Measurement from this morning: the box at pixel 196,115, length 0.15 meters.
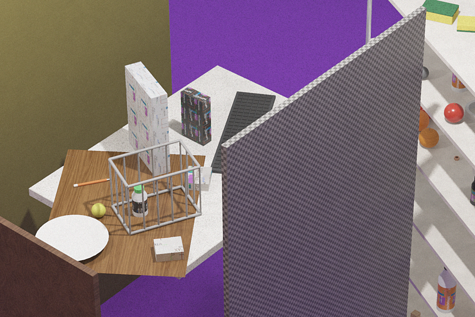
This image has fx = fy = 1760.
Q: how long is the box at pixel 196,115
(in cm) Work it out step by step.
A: Physical size ≈ 15.0 cm, as given
There's nothing to calculate: the length is 15.0 cm.
